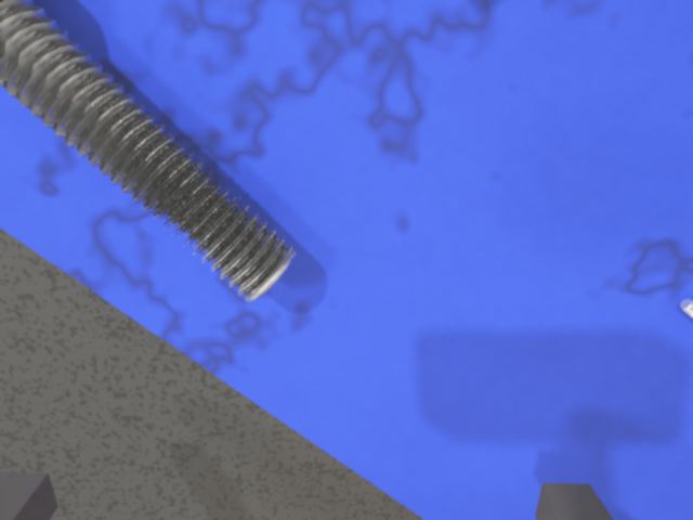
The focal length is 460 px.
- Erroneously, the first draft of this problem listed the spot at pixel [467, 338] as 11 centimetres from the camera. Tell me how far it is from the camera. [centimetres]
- I'd say 12.3 cm.
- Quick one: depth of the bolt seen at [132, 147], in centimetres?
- Close to 8.7 cm.
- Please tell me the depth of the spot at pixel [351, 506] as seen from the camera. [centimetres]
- It's roughly 15 cm from the lens.
